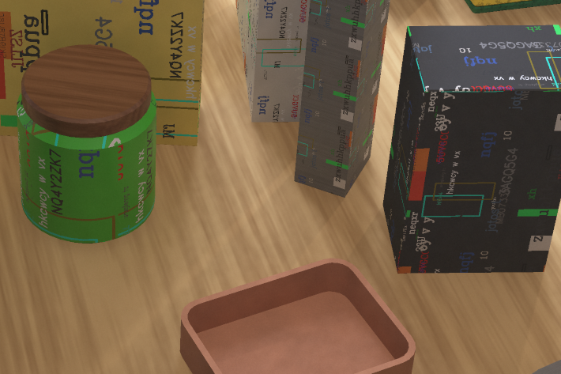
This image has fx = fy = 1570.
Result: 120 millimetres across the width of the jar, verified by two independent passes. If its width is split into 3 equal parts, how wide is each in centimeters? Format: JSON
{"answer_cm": 4}
